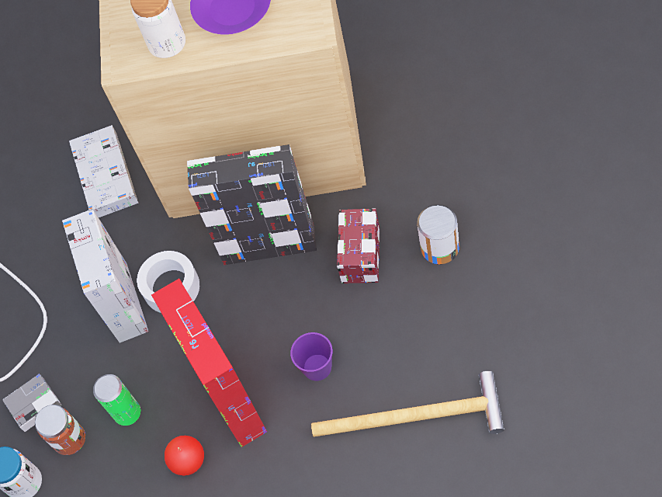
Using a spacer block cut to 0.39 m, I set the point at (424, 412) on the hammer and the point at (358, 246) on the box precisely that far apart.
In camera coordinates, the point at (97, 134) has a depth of 2.96 m.
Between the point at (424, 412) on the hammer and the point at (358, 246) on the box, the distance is 0.39 m.
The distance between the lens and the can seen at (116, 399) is 2.52 m.
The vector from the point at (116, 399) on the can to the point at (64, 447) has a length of 0.18 m.
